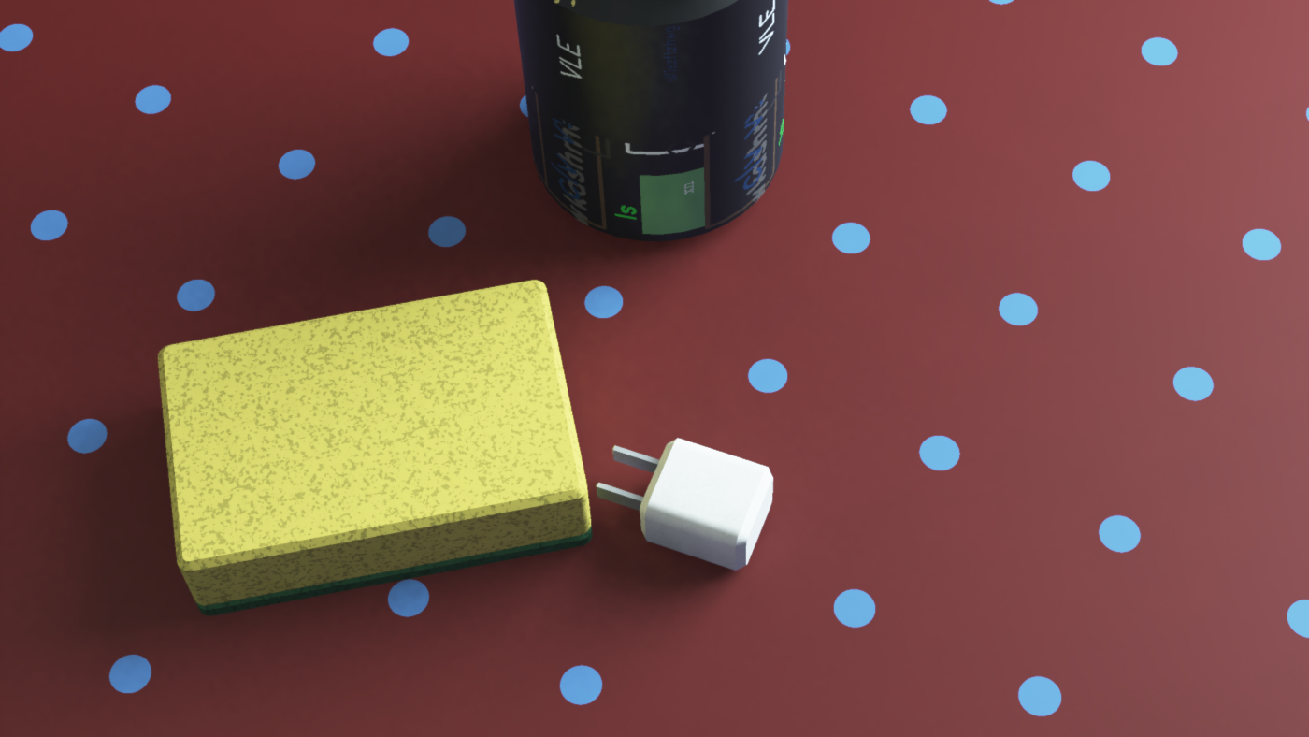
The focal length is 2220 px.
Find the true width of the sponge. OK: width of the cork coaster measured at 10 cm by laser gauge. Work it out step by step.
Distance from the camera ≈ 63.1 cm
Opposite edges: (342, 314), (392, 581)
Size in the image = √((392 − 342)² + (581 − 314)²) = 272 px
True size = distance from the camera × size in the image ÷ focal length = 63.1 × 272 ÷ 2220 = 7.7 cm
